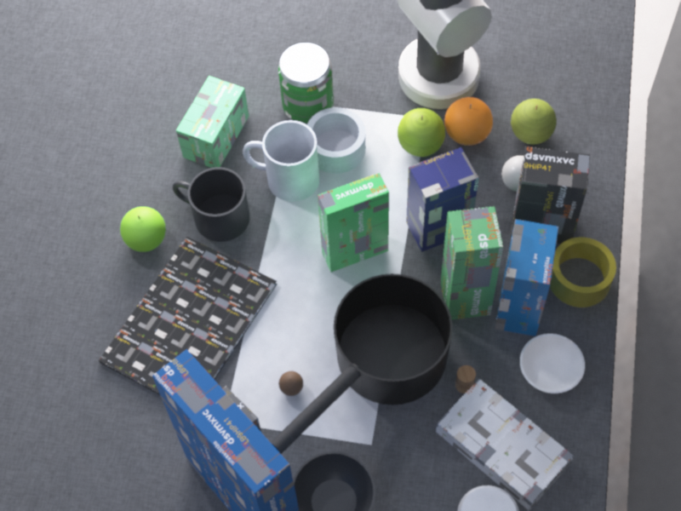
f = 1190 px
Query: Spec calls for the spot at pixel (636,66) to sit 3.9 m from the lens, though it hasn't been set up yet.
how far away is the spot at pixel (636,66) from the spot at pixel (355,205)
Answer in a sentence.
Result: Between the spot at pixel (355,205) and the spot at pixel (636,66), the distance is 1.4 m.
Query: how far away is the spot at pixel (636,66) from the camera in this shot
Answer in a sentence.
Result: The scene depth at the spot at pixel (636,66) is 2.9 m.
